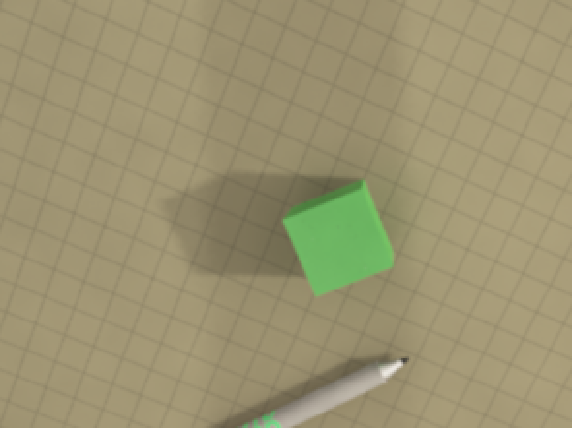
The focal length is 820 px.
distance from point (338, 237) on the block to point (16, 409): 182 millimeters
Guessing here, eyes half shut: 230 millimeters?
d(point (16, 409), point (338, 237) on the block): 182 millimeters
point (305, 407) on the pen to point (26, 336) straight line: 133 millimeters
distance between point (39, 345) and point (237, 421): 97 millimeters
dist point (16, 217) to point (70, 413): 95 millimeters
